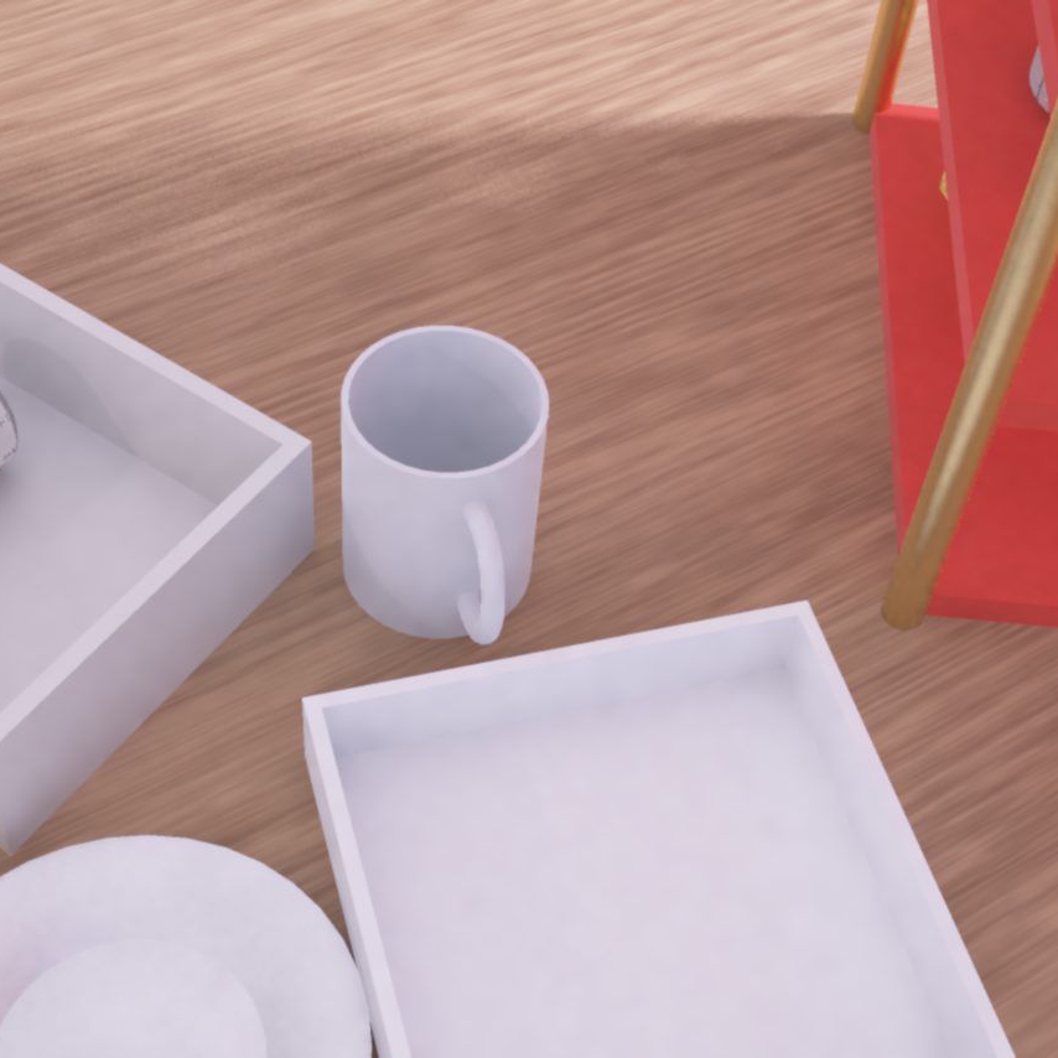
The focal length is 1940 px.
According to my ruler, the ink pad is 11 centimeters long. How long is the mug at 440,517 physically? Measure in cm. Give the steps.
Depth ≈ 85.8 cm
Opposite edges: (419, 635), (453, 326)
Span in pixels = √((453 - 419)² + (635 - 326)²) = 311 px
Actual span = depth × span in pixels / focal length = 85.8 × 311 / 1940 = 13.8 cm
